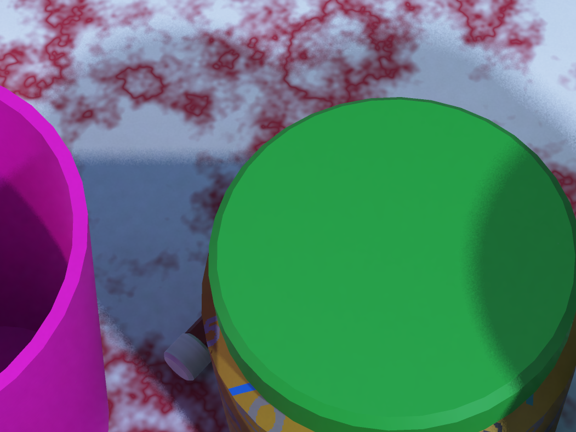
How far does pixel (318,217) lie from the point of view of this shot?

29.3cm

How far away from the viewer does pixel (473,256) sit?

28.7cm

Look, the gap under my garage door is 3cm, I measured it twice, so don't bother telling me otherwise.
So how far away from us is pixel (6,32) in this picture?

44.3cm

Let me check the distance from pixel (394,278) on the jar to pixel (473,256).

1.7cm

